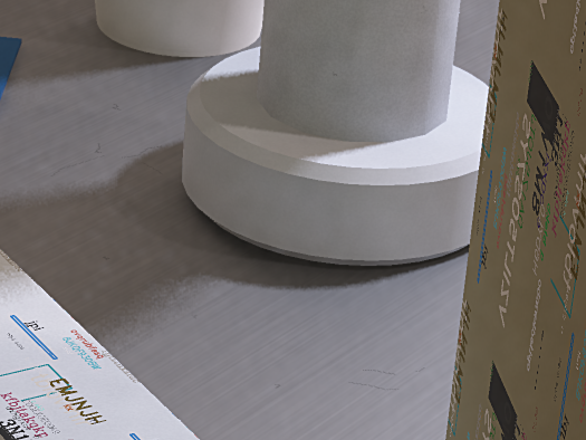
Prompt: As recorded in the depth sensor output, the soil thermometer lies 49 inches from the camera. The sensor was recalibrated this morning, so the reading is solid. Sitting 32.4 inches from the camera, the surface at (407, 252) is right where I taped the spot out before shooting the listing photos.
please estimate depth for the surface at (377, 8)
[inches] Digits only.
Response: 31.7

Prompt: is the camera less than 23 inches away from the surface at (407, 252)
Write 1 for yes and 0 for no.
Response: 0

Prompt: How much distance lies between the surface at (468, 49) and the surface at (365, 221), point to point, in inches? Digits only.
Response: 7.8

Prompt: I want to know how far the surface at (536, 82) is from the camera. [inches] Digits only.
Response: 23.9

